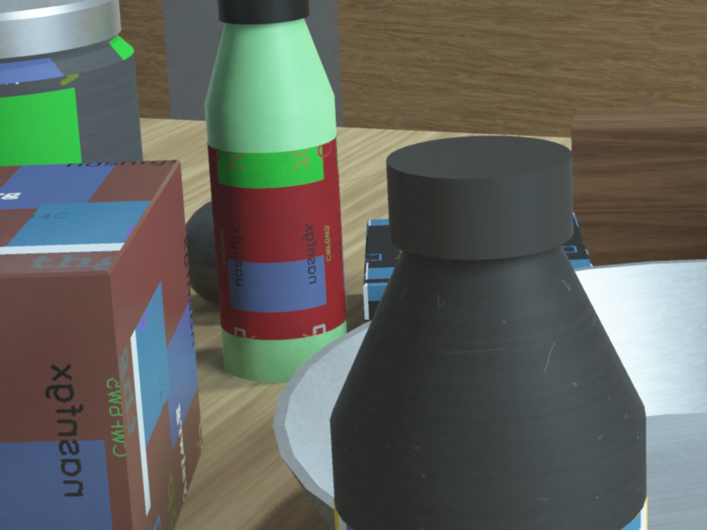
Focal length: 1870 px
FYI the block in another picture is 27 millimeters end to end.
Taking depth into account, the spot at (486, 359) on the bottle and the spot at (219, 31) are 3129 millimeters apart.
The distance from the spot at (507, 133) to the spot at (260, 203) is 3837 millimeters.
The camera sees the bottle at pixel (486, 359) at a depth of 292 millimeters.
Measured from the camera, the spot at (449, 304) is 294 millimeters away.
